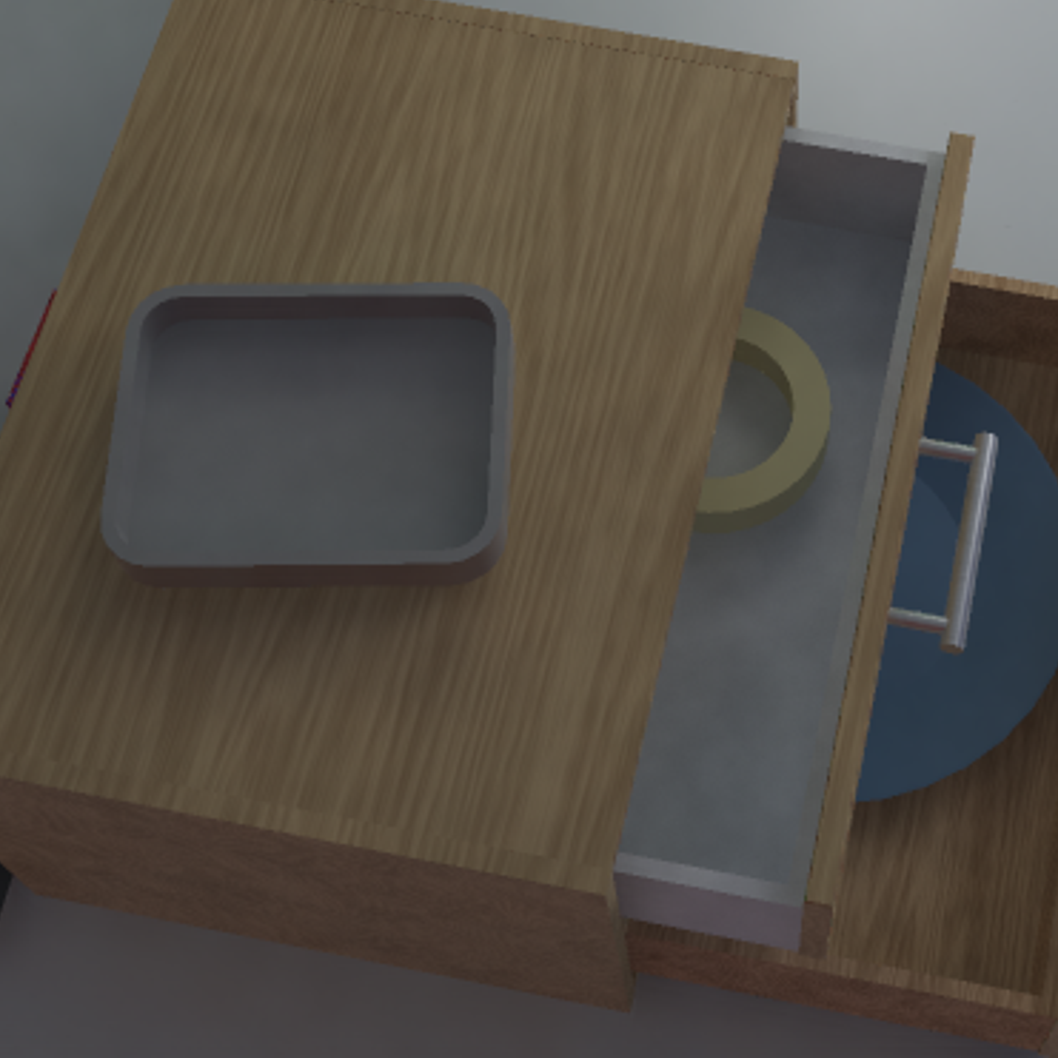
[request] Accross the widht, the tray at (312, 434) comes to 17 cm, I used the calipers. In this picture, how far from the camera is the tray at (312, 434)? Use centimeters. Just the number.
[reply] 97.9
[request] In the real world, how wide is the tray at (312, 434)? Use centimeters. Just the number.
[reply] 17
